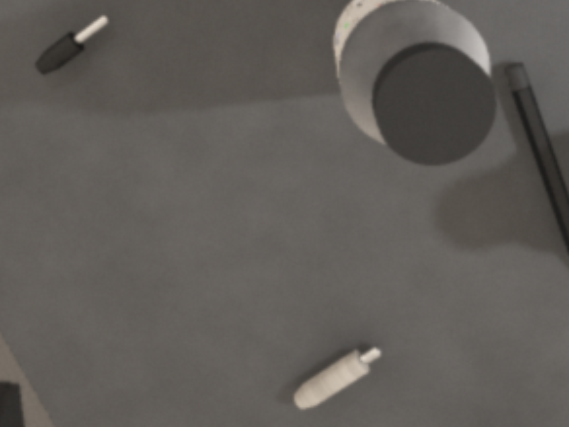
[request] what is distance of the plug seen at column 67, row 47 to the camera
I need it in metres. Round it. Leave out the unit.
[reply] 0.3
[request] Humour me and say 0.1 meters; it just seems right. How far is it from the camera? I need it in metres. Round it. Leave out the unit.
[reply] 0.3
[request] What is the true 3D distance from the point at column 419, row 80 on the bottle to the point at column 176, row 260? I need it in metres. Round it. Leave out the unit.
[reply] 0.2
